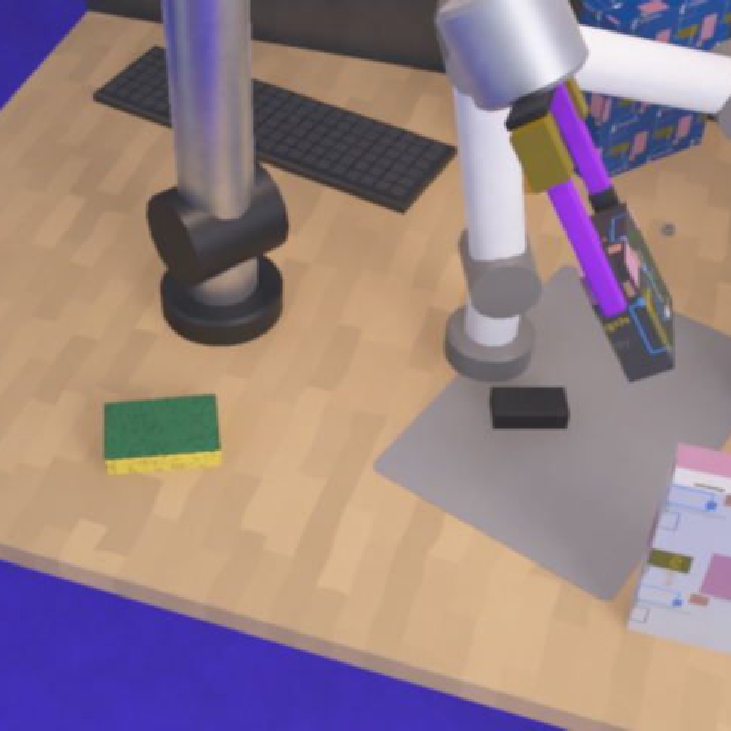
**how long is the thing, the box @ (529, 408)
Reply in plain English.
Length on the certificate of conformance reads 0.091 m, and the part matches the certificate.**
0.091 m end to end.

